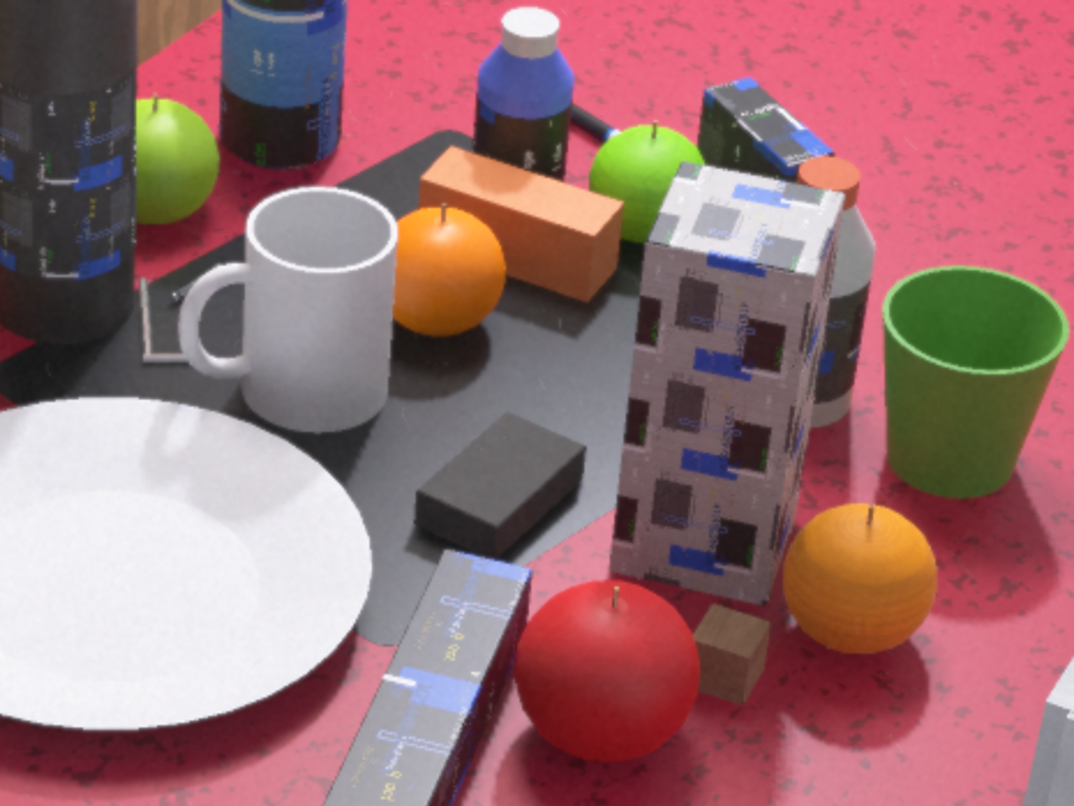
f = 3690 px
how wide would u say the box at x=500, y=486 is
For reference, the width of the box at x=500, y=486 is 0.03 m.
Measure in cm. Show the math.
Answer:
Real size = 3.0 cm, as given
So the width is 3.0 cm.
